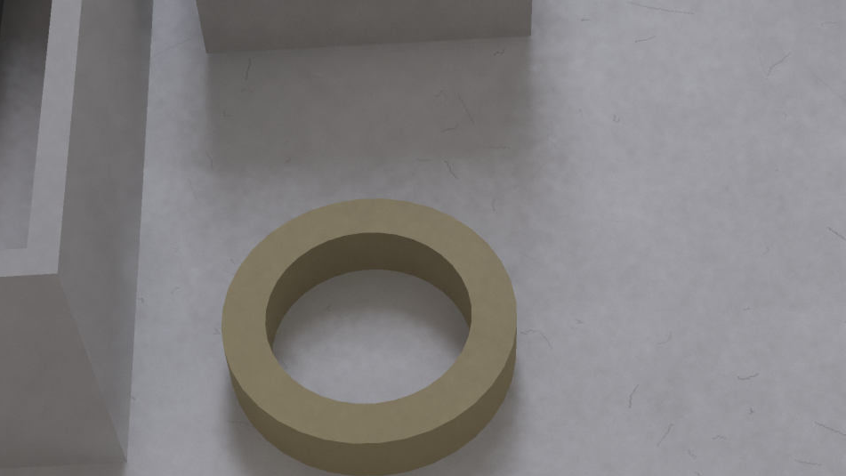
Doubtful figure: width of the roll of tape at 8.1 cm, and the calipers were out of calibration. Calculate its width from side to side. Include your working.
Distance ≈ 60.4 cm
Endpoints: (222, 337), (516, 337)
Apparent size = 516 − 222 = 294 px
Focal length ≈ 1660 px
Physical size = distance × apparent size ÷ focal length = 60.4 × 294 ÷ 1660 = 10.7 cm
